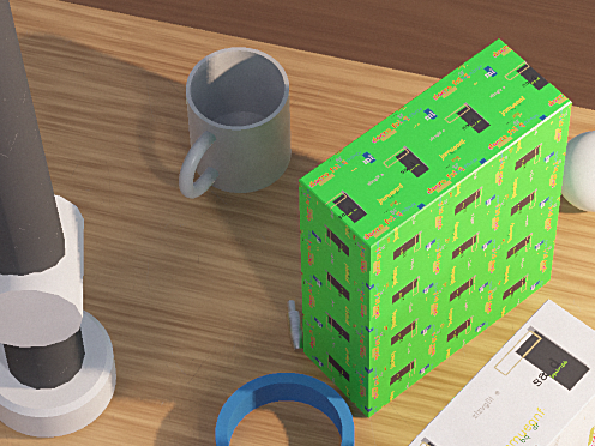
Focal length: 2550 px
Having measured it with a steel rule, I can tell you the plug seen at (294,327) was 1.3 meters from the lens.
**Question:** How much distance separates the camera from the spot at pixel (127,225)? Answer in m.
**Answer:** roughly 1.35 meters

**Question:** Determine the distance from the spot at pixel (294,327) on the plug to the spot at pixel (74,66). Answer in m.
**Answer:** roughly 0.21 meters

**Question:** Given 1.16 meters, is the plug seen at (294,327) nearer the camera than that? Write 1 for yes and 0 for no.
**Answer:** 0

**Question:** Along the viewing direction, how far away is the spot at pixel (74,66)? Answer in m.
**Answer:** roughly 1.41 meters

